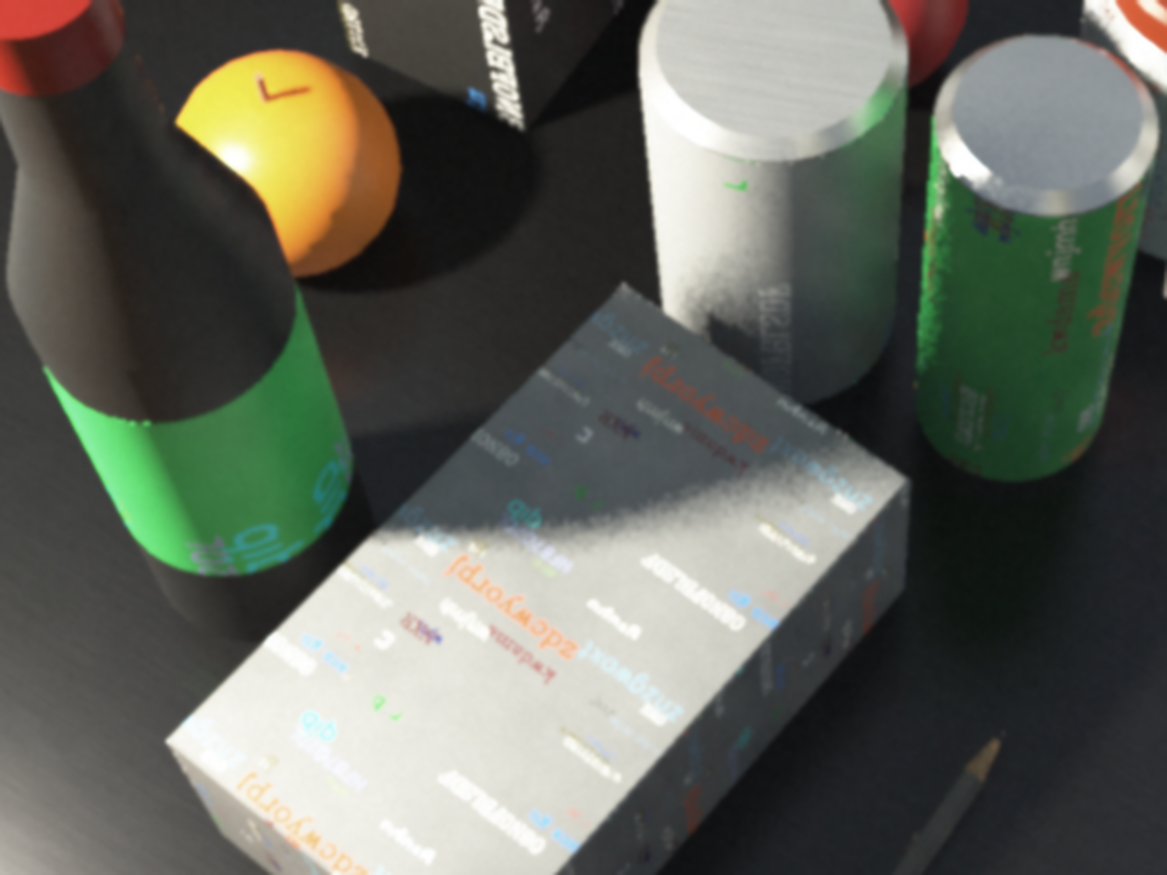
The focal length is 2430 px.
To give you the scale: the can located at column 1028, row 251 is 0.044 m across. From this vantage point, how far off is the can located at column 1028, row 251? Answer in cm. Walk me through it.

Physical size ≈ 4.4 cm (your figure)
Endpoints: (926, 243), (1130, 273)
Apparent size = √((1130 − 926)² + (273 − 243)²) = 206 px
Depth = focal length × physical size ÷ apparent size = 2430 × 4.4 ÷ 206 = 51.9 cm
